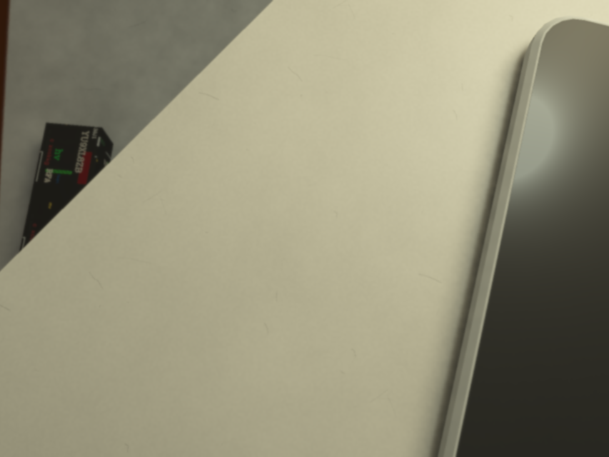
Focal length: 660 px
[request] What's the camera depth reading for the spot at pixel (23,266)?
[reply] around 0.151m
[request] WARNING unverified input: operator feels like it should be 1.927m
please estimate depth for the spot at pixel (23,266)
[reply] around 0.151m
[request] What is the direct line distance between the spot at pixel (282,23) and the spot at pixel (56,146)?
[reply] around 0.383m
